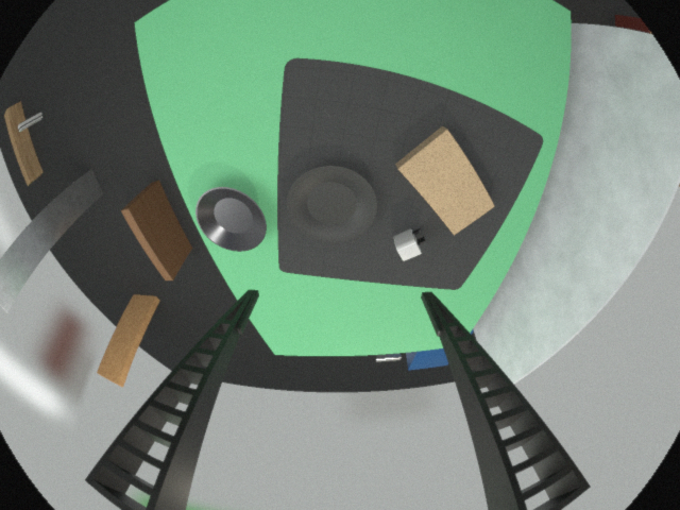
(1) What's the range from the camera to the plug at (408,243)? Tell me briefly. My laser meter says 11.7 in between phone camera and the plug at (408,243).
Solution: 11.7 in.
